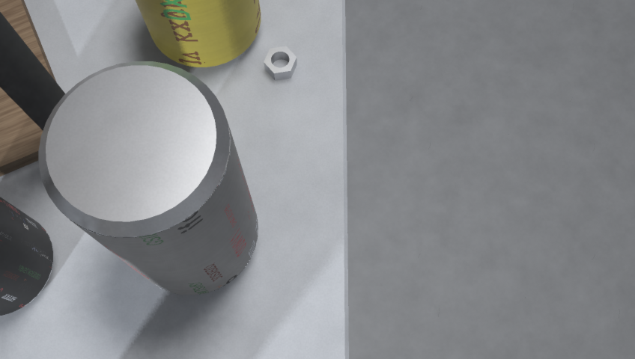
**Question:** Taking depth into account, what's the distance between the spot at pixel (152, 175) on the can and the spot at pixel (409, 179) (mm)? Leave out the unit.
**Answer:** 1140

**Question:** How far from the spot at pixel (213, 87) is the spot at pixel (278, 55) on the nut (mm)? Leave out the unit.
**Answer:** 41

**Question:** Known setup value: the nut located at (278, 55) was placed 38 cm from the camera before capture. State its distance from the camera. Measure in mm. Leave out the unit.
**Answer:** 380

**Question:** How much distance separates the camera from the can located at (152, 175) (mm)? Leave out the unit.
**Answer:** 225

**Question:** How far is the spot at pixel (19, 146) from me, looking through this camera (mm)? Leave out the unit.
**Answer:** 355

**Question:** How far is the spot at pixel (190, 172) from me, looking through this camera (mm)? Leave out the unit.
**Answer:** 225

